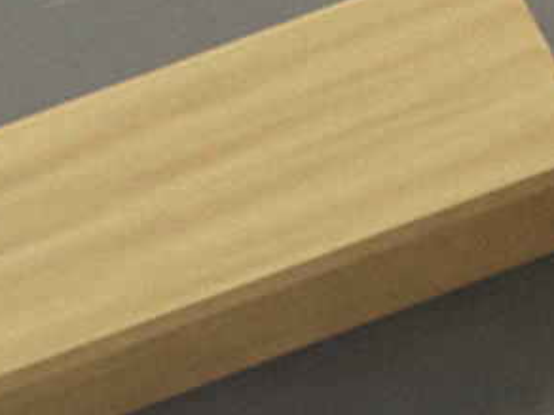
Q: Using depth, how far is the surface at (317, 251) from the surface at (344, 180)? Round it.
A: ~0.01 metres
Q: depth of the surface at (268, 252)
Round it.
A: ~0.67 metres
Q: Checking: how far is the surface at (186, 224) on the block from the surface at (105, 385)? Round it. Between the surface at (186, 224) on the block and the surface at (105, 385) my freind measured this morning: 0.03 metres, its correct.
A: 0.03 metres
